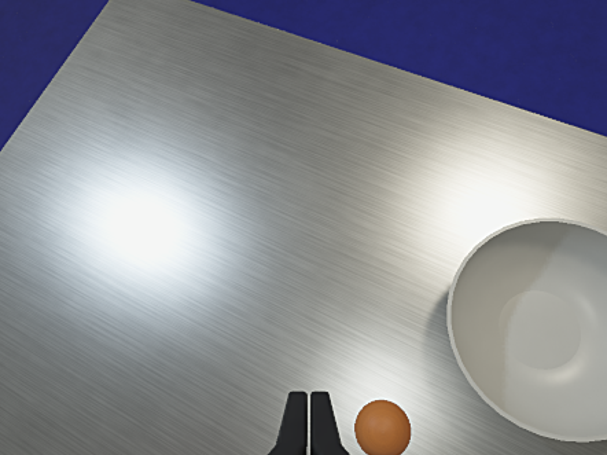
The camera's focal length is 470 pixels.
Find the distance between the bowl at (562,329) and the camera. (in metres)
The depth is 0.369 m.
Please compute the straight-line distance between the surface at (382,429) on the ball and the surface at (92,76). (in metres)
It's about 0.475 m.
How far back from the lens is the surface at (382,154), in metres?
The surface at (382,154) sits about 0.447 m away.
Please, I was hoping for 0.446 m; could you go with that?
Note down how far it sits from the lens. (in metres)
0.447 m from the camera.
